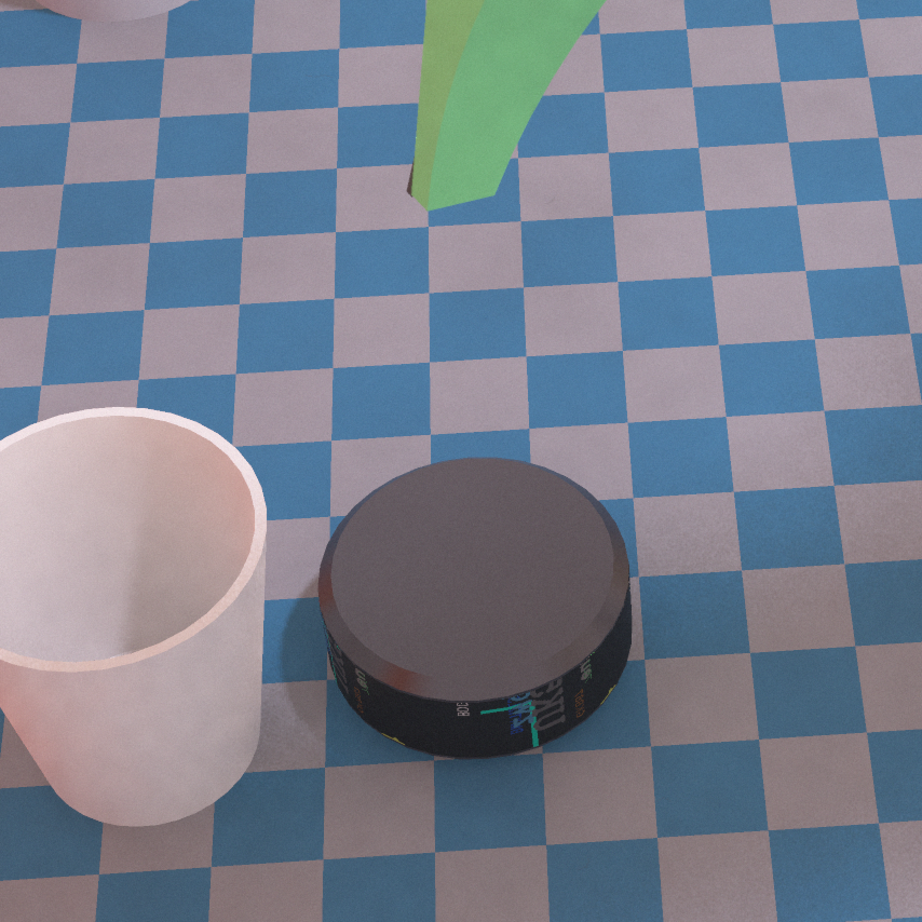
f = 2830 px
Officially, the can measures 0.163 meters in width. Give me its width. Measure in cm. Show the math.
Actual size ≈ 16.3 cm (as stated)
Answer: 16.3 cm
